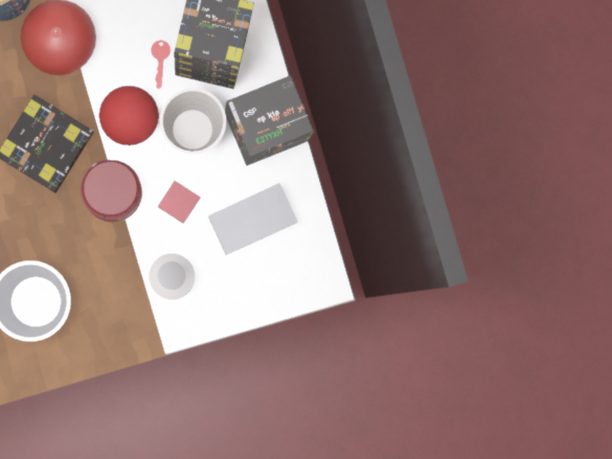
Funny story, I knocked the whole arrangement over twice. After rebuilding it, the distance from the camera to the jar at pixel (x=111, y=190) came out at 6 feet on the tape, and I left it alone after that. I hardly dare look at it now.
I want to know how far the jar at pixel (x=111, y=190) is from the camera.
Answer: 6 feet
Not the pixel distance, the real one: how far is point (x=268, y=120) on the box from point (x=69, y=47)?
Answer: 0.6 feet
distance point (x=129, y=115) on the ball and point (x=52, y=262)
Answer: 0.5 feet
